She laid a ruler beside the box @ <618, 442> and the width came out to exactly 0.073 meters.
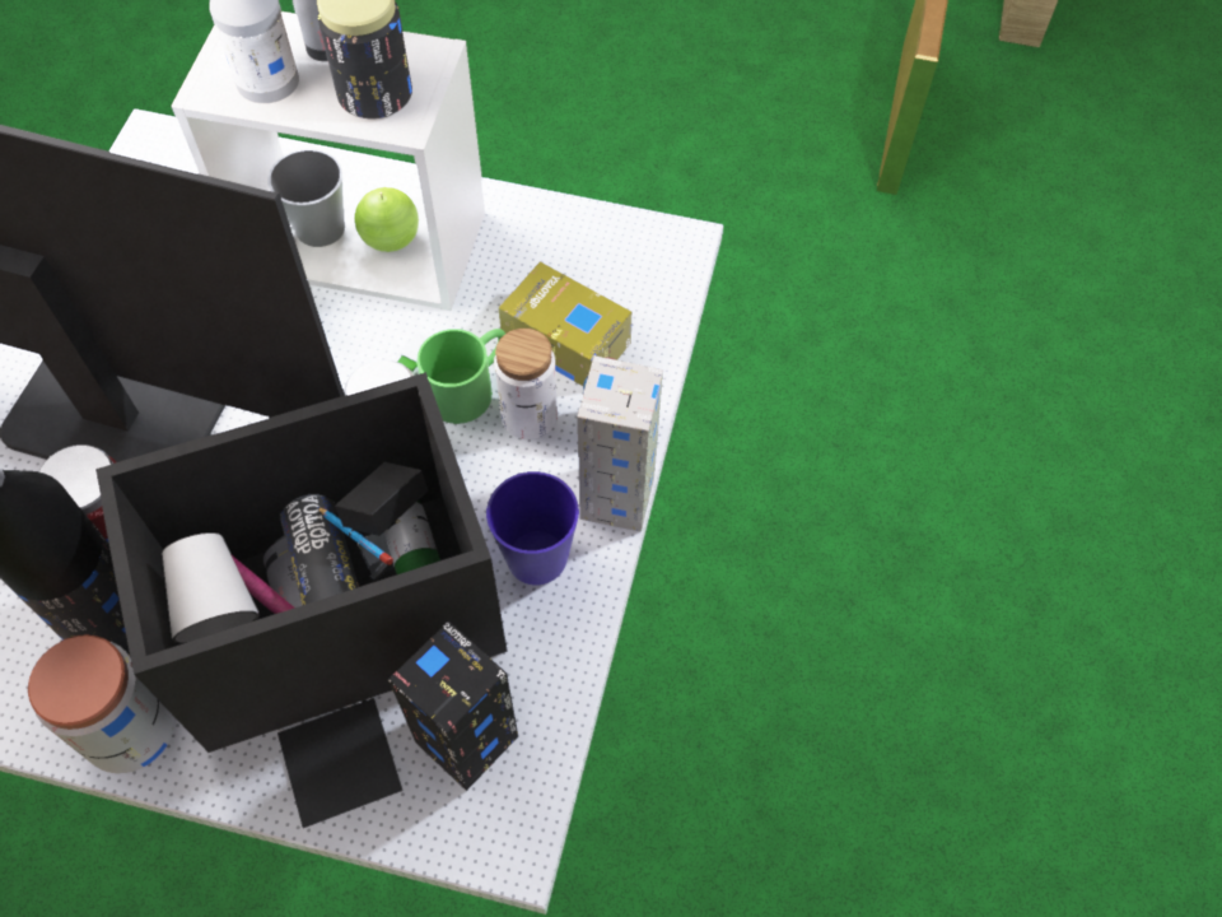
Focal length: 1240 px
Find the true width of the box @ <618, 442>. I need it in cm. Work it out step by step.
Physical size = 7.3 cm, as given
There's nothing to calculate: the width is 7.3 cm.
